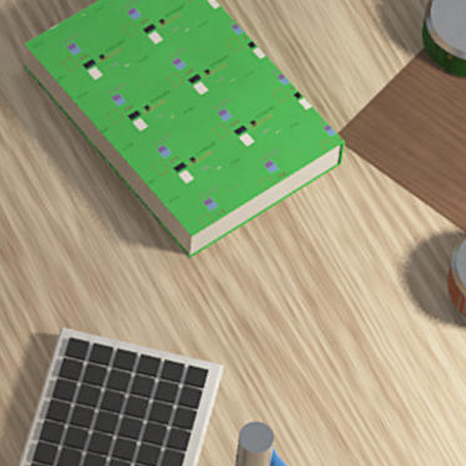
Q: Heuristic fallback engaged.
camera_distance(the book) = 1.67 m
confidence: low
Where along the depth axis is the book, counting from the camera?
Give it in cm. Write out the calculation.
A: Actual size: about 15.8 cm
Endpoints: (110, 166), (252, 43)
Apparent size = sqrt((252 - 110)^2 + (166 - 43)^2) = 188 px
Focal length: about 3530 px
Depth = focal length * actual size / apparent size = 3530 * 15.8 / 188 = 296.7 cm
